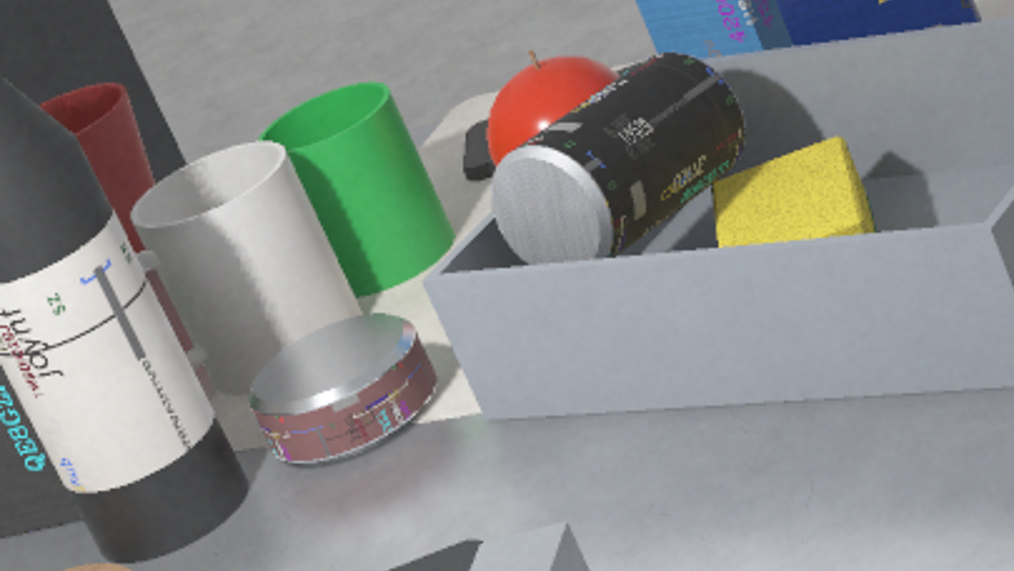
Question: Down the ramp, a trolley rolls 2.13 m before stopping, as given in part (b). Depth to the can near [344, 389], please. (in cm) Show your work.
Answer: True size ~ 8.5 cm
Edge pixels: (261, 430), (425, 348)
Apparent size = sqrt((425 - 261)**2 + (430 - 348)**2) = 183 px
Focal length ~ 3490 px
Depth = focal length * true size / apparent size = 3490 * 8.5 / 183 = 162.1 cm
